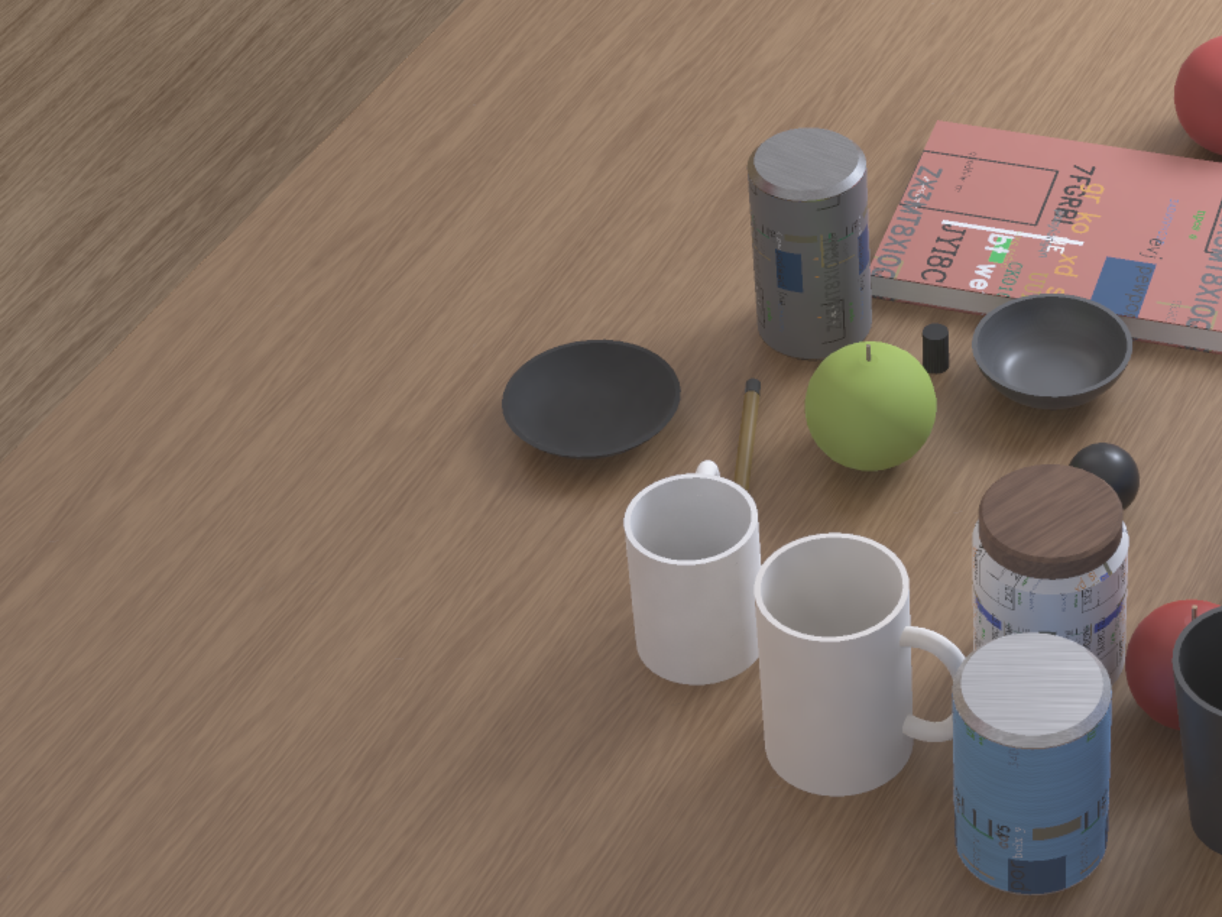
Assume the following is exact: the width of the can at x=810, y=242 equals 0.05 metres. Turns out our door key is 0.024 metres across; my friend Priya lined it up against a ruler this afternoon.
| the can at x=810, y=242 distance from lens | 1.41 metres. |
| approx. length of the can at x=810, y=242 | 0.1 metres. |
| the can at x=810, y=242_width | 0.05 metres. |
